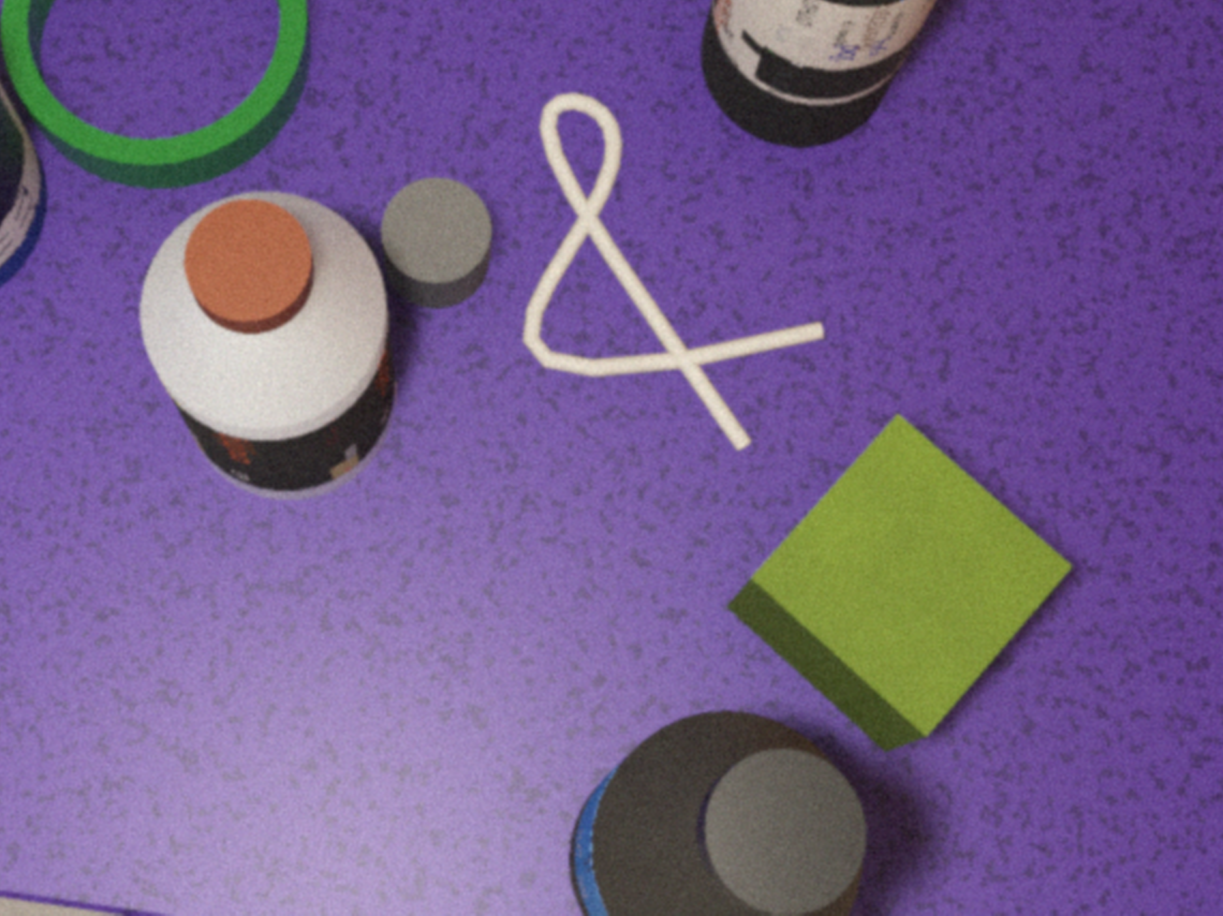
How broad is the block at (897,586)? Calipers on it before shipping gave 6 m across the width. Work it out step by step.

6 m can't be right, so I'll go by the picture.
Distance ≈ 61.6 cm
Edge pixels: (809, 510), (985, 665)
Size in the image = sqrt((985 - 809)^2 + (665 - 510)^2) = 235 px
Focal length ≈ 2330 px
Real size = distance * size in the image / focal length = 61.6 * 235 / 2330 = 6.2 cm
